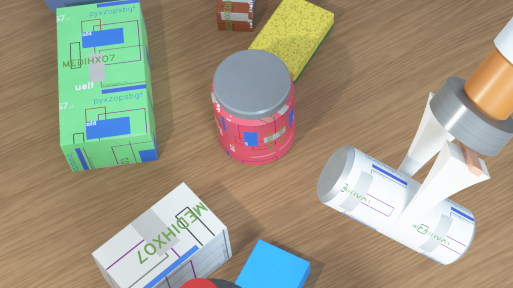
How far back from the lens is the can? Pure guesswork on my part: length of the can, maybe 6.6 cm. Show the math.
Real size ≈ 14.0 cm
Opposite edges: (323, 167), (470, 244)
Apparent size = √((470 − 323)² + (244 − 167)²) = 166 px
Focal length ≈ 920 px
Depth = focal length × real size ÷ apparent size = 920 × 14.0 ÷ 166 = 77.6 cm
